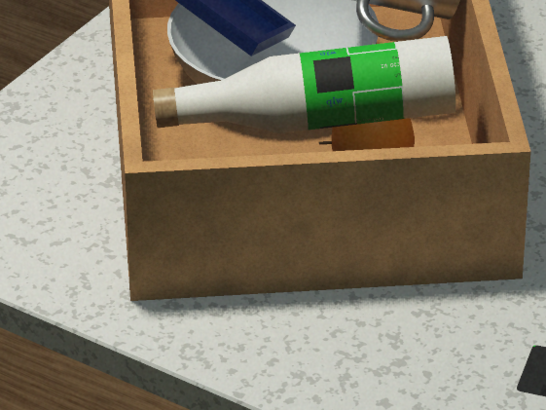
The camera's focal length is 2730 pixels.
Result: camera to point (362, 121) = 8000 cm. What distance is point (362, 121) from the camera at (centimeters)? I think there's been a mix-up: it looks like 211 cm, not 8000 cm.
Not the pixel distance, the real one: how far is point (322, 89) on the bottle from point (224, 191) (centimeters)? 13 cm.
